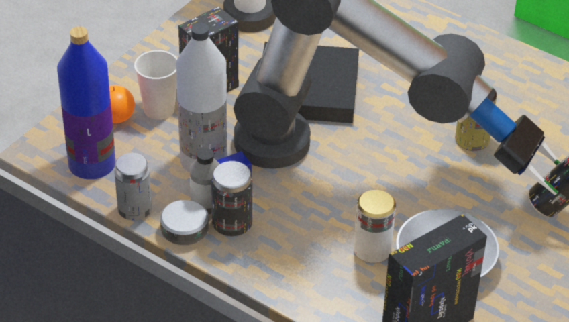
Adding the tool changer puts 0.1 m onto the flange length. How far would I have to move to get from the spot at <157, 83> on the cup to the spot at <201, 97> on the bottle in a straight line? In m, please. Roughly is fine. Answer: 0.2 m
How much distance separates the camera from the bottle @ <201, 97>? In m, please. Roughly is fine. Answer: 2.6 m
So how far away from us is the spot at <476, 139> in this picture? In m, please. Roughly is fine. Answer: 2.7 m
